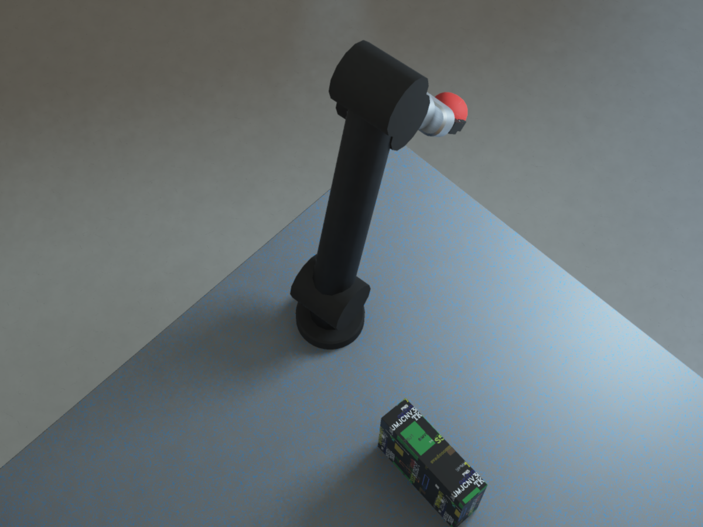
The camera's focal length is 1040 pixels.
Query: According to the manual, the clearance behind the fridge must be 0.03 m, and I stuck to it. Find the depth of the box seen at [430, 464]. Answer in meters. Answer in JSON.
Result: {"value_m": 1.85}
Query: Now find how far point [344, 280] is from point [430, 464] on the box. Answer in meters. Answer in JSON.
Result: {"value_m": 0.38}
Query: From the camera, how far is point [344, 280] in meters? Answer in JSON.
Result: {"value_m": 1.96}
